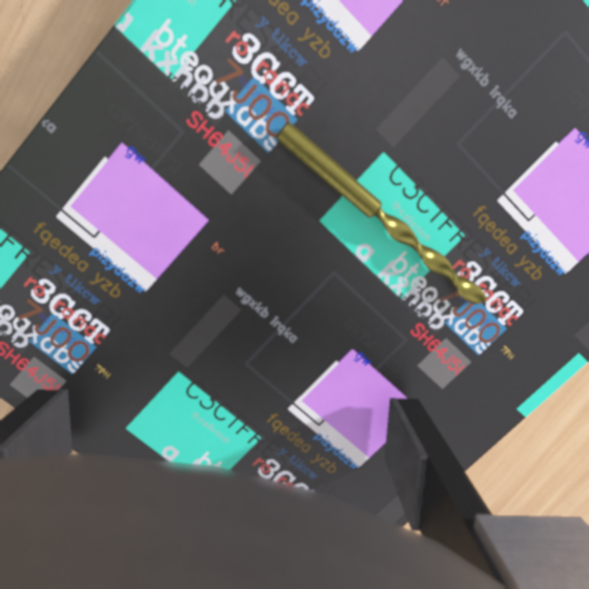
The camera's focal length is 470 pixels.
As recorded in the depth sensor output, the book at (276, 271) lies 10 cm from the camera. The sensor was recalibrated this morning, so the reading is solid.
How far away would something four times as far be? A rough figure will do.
40 cm.
